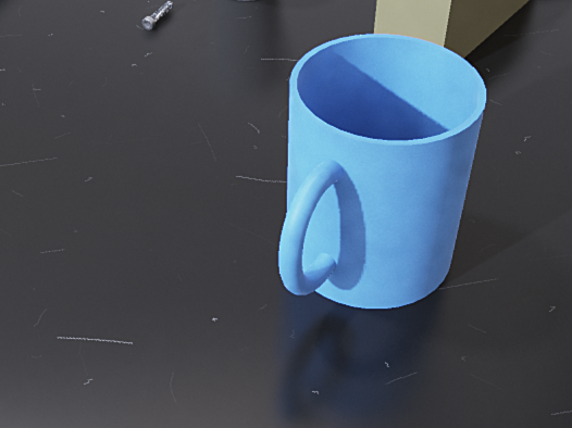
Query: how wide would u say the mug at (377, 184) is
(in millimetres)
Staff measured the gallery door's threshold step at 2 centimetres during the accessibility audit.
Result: ~81 mm
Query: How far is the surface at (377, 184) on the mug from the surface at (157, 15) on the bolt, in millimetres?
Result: ~306 mm
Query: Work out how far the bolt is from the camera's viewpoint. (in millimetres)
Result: ~596 mm
